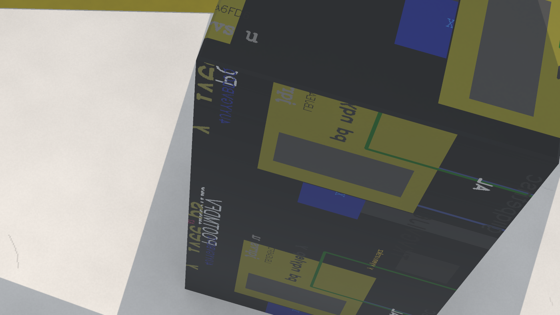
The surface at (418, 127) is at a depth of 0.228 meters.
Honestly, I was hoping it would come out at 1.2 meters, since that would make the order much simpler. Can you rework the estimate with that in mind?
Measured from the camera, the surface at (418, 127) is 0.228 meters away.
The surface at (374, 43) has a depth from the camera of 0.235 meters.
